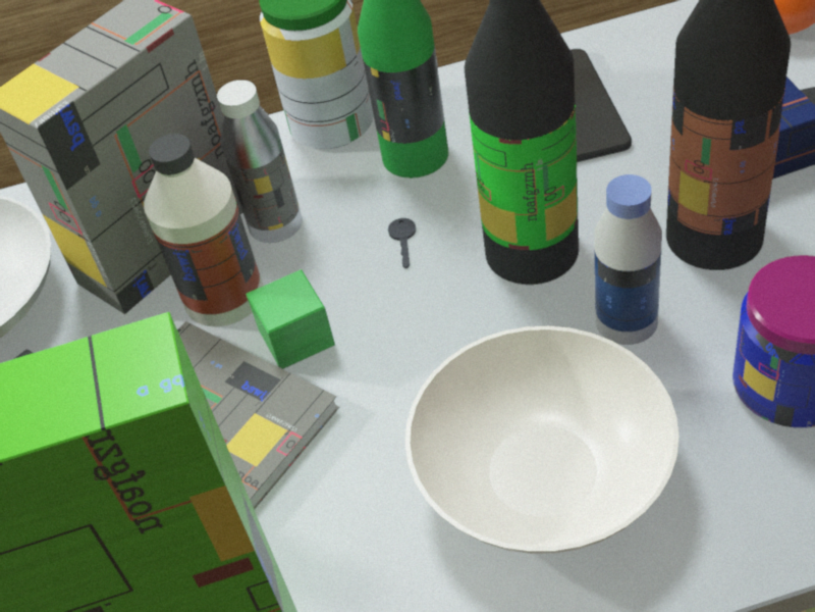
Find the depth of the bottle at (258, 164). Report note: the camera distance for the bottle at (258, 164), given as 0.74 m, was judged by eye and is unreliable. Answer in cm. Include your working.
Real size ≈ 4.5 cm
Endpoints: (230, 169), (285, 153)
Apparent size = √((285 - 230)² + (169 - 153)²) = 57 px
Focal length ≈ 1180 px
Distance = focal length × real size / apparent size = 1180 × 4.5 / 57 = 93.2 cm
